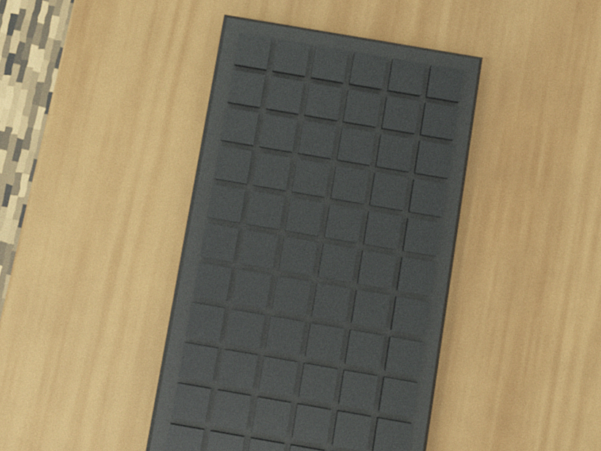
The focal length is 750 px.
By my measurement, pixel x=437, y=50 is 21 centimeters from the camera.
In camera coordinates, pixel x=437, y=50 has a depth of 21 centimeters.
